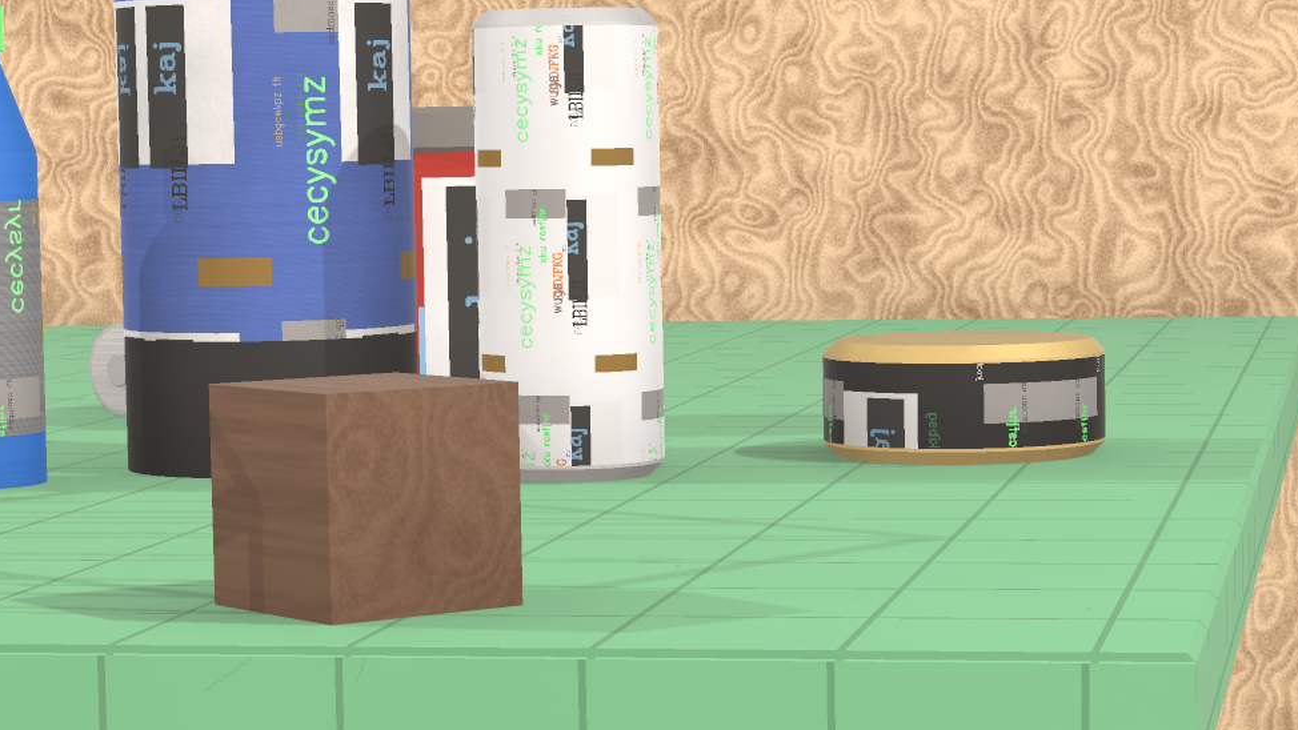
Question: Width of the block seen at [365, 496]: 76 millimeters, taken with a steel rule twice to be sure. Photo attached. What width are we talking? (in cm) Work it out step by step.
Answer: True size ≈ 7.6 cm (as stated)
So the width is 7.6 cm.
